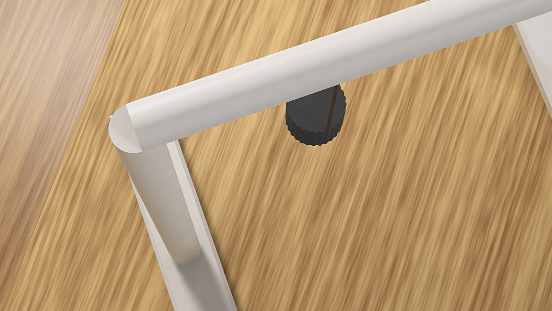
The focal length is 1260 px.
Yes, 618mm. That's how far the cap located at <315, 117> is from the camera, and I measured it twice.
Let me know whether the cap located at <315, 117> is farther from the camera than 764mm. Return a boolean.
false
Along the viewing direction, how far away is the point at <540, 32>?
around 831mm
